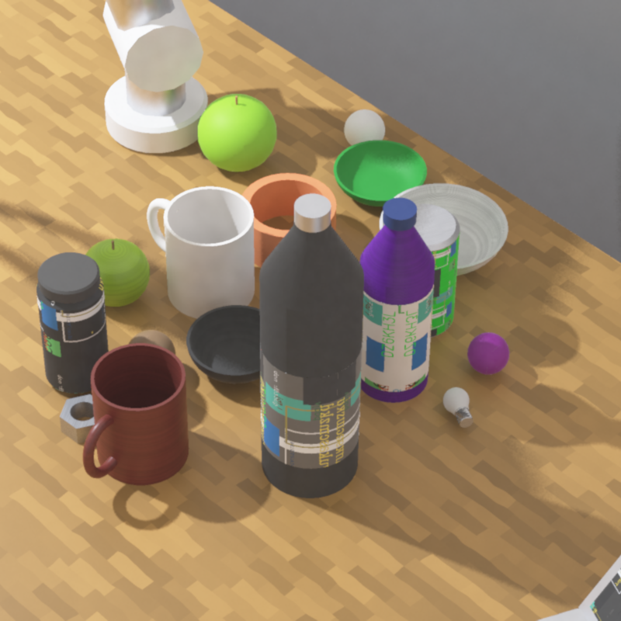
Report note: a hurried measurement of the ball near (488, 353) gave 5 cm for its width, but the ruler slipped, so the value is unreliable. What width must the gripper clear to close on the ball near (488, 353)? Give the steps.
Distance from the camera ≈ 208.7 cm
Endpoints: (467, 353), (508, 353)
Span in the image = 508 - 467 = 41 px
Focal length ≈ 2220 px
Actual span = distance from the camera × span in the image / focal length = 208.7 × 41 / 2220 = 3.9 cm
